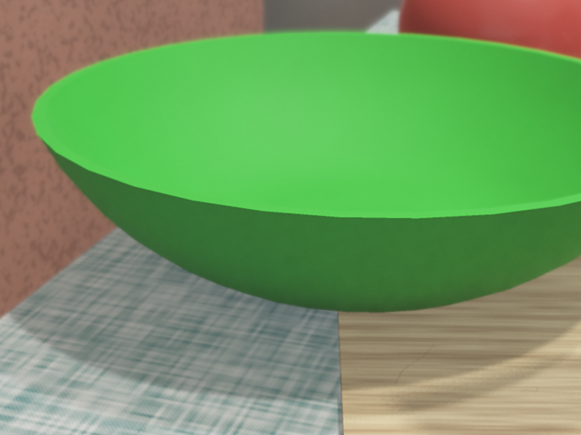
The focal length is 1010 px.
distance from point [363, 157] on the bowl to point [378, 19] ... 160 cm
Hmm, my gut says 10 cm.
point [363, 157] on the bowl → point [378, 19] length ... 160 cm
